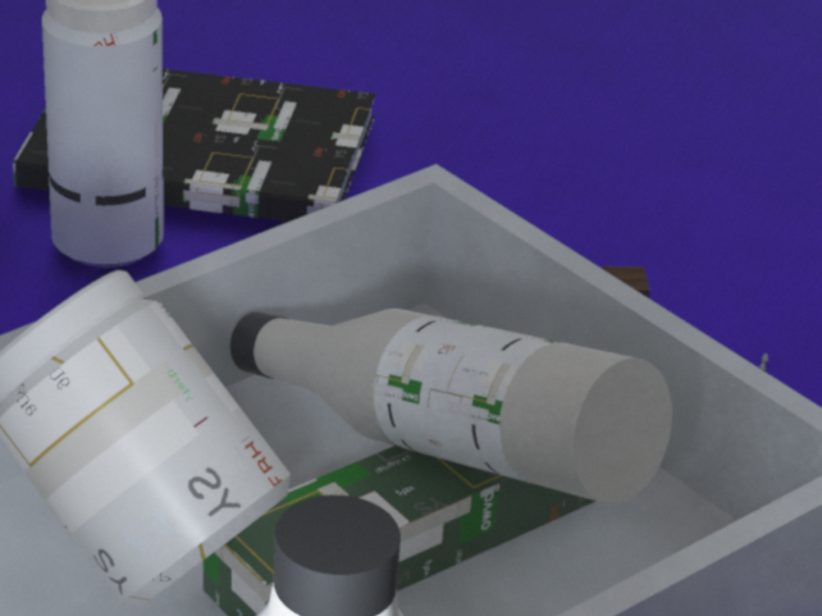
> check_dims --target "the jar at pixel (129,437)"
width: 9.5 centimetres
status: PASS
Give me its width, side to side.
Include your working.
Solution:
Actual size = 9.5 cm (your figure)
Answer: 9.5 cm
